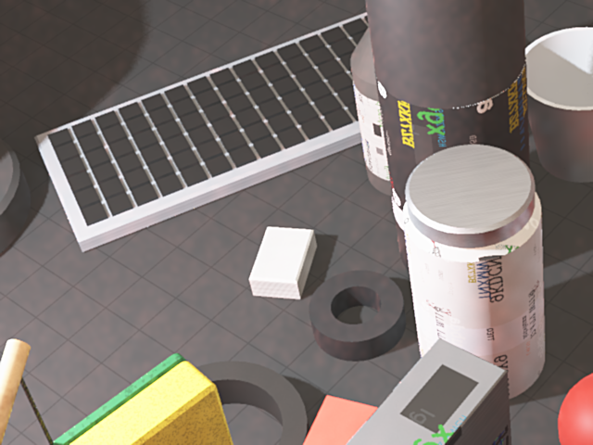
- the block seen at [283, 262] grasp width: 0.035 meters
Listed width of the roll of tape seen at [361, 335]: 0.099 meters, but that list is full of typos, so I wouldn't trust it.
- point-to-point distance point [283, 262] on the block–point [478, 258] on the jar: 0.203 meters
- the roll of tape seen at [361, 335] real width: 0.058 meters
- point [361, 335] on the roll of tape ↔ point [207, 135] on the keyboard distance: 0.234 meters
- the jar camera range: 0.685 meters
